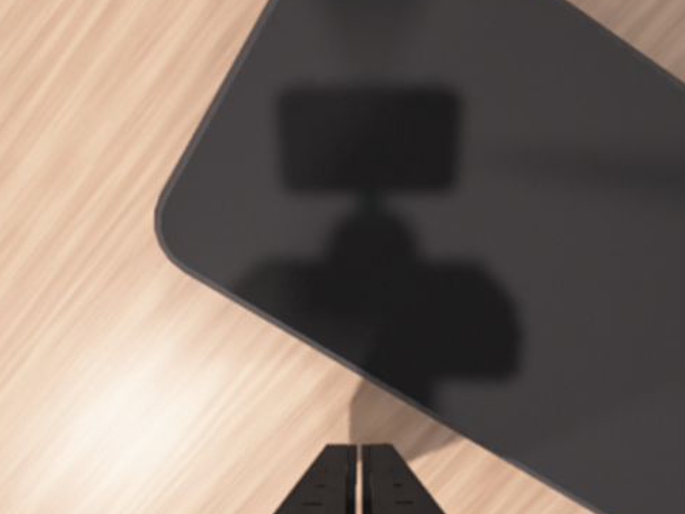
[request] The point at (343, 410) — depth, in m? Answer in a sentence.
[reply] The distance between the lens and the point at (343, 410) is 0.107 metres.
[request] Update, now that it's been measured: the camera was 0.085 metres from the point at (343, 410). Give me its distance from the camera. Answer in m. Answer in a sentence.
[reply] In camera coordinates, the point at (343, 410) has a depth of 0.085 metres.
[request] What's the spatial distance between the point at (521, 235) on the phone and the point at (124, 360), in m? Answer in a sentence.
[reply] The straight-line distance between the point at (521, 235) on the phone and the point at (124, 360) is 0.066 metres.
